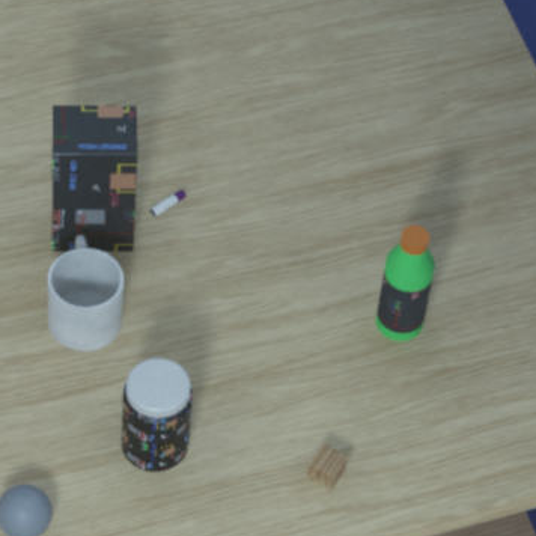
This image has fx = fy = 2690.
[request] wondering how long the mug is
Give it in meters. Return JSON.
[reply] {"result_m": 0.12}
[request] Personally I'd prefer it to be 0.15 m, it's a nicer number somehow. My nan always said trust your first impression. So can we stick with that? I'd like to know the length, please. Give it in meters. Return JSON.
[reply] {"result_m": 0.12}
